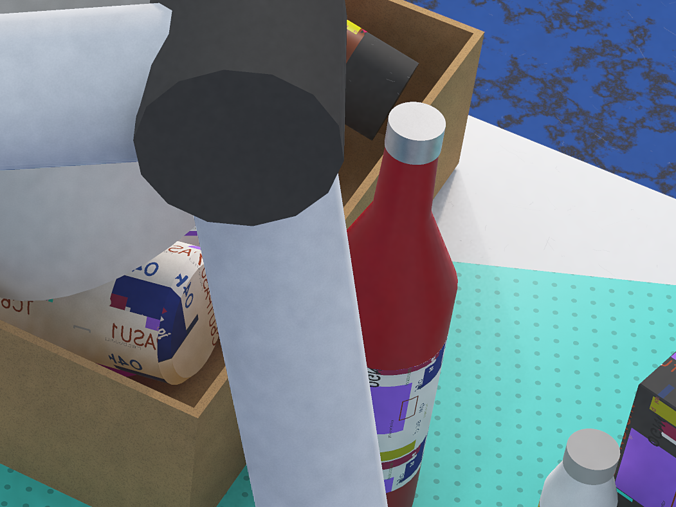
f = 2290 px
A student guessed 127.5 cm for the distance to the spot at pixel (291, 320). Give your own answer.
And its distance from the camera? 95.7 cm.
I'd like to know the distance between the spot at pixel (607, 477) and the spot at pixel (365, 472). 26.2 cm.
